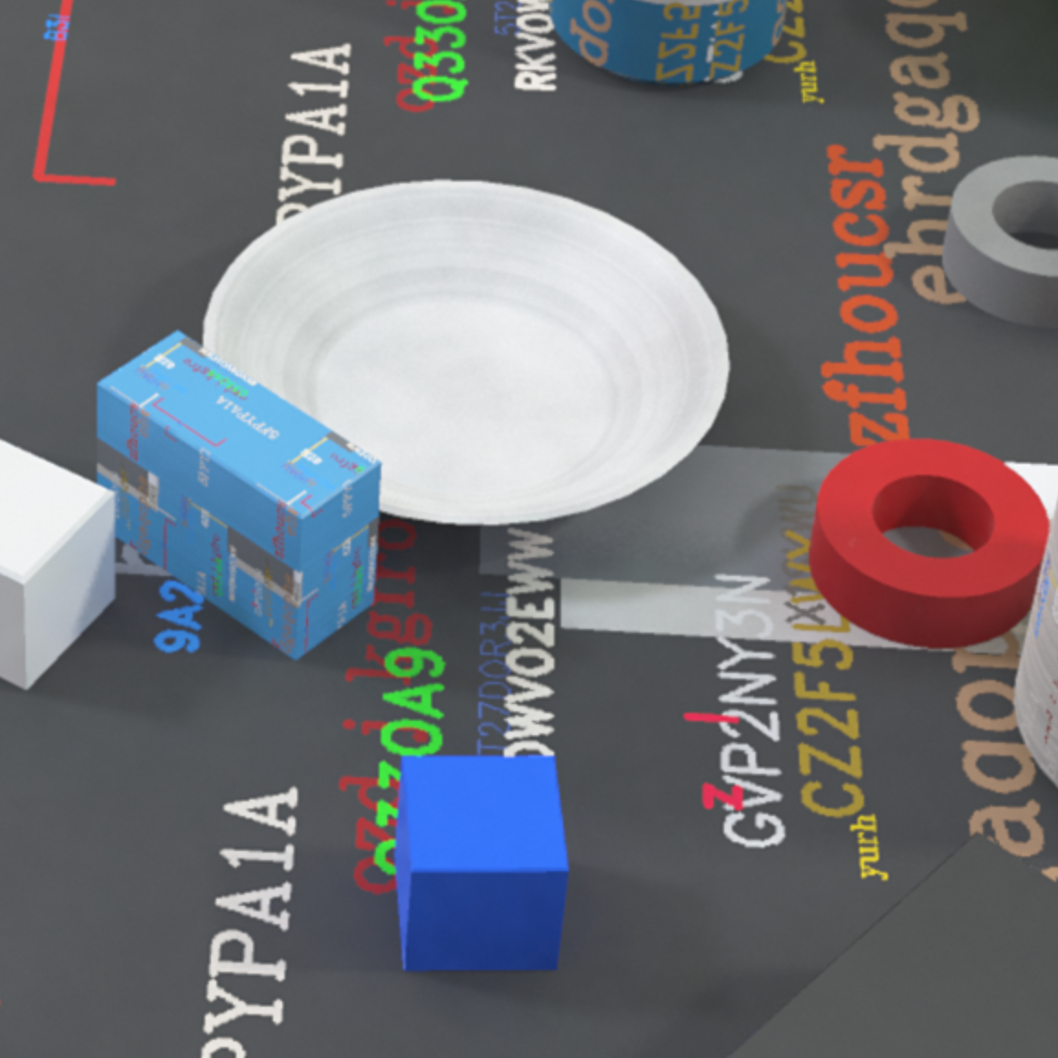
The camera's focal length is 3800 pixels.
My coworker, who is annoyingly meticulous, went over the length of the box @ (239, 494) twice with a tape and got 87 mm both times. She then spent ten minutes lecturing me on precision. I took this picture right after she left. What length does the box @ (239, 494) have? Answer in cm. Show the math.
Real size ≈ 8.7 cm (your figure)
There's nothing to calculate: the length is 8.7 cm.
